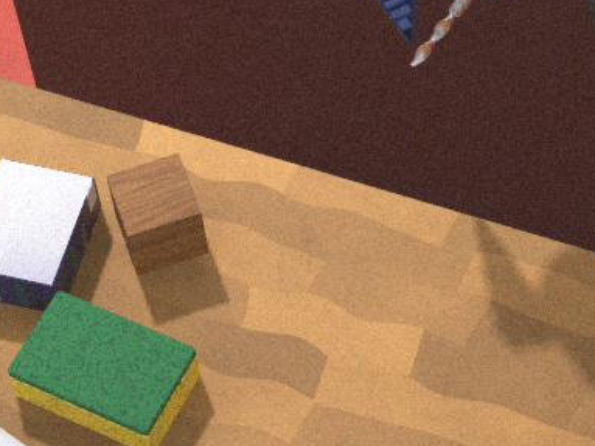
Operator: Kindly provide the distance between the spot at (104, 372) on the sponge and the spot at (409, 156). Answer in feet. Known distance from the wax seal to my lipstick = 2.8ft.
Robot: 1.9ft
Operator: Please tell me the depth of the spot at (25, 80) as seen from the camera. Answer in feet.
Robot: 7.6ft
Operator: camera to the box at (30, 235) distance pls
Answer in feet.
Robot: 4.8ft
